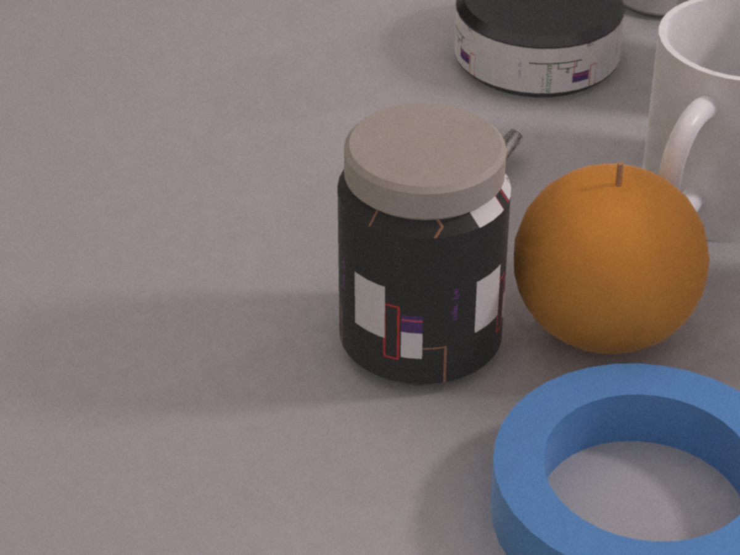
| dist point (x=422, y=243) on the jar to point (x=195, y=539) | 137 millimetres |
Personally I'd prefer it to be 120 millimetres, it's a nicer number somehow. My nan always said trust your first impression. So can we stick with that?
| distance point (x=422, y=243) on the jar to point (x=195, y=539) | 137 millimetres |
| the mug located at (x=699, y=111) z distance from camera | 724 millimetres |
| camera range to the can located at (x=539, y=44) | 849 millimetres |
